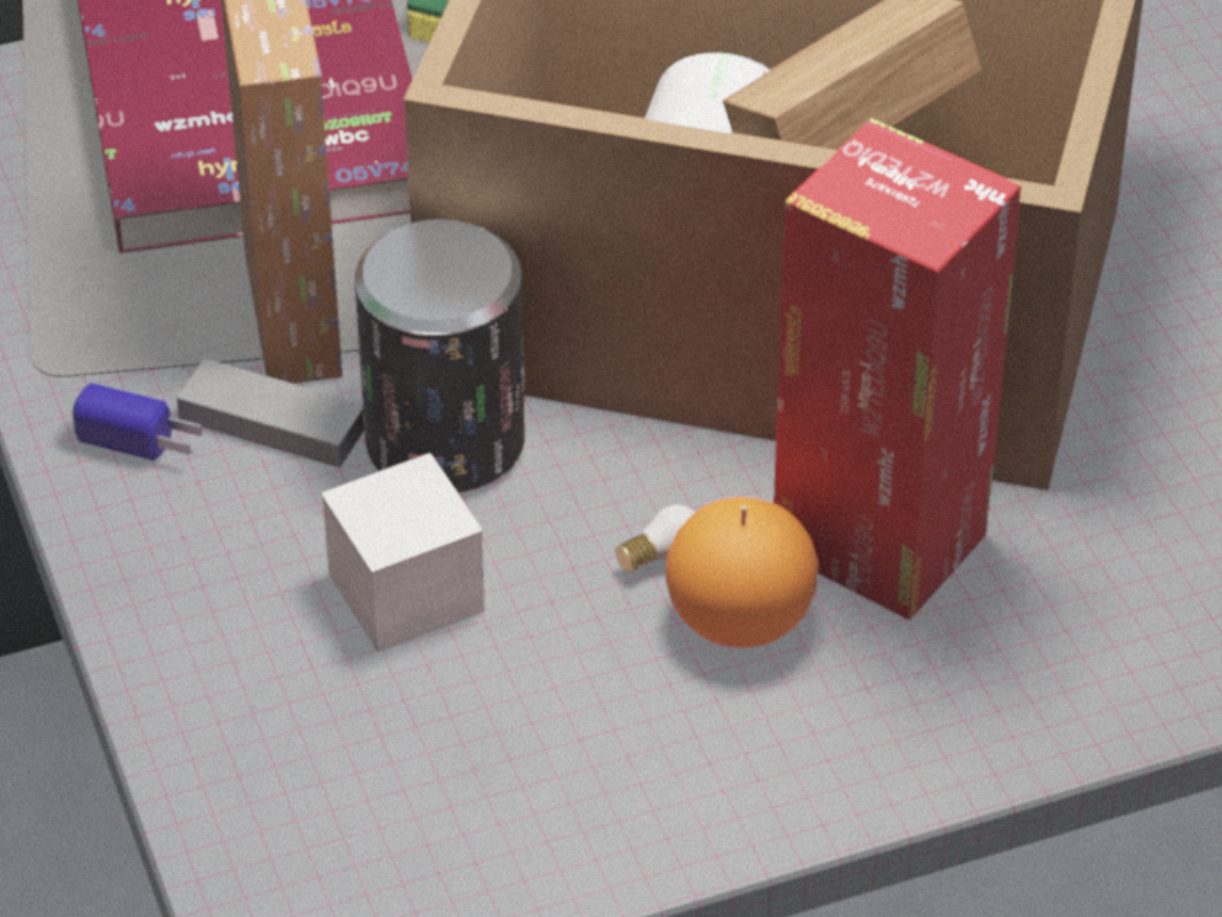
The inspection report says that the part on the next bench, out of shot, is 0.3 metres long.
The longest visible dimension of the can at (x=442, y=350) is 0.1 metres.
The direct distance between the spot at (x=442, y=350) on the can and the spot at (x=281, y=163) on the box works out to 0.1 metres.
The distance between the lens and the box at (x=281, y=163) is 1.7 metres.
